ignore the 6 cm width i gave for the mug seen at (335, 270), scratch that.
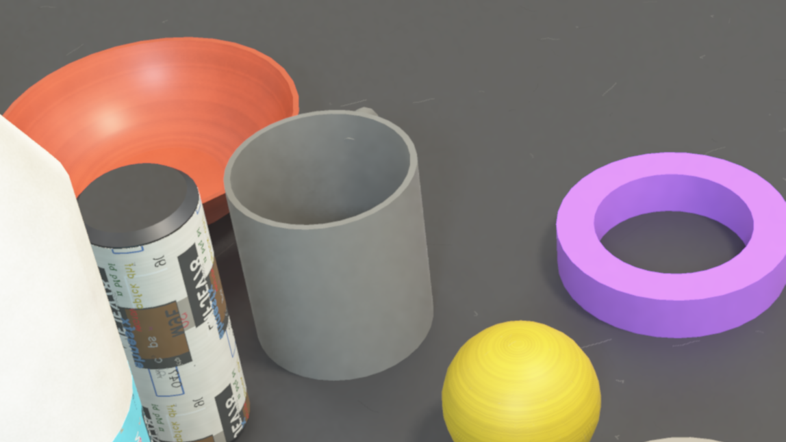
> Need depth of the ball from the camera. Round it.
56 cm
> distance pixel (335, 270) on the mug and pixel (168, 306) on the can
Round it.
8 cm
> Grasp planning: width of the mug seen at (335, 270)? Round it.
9 cm
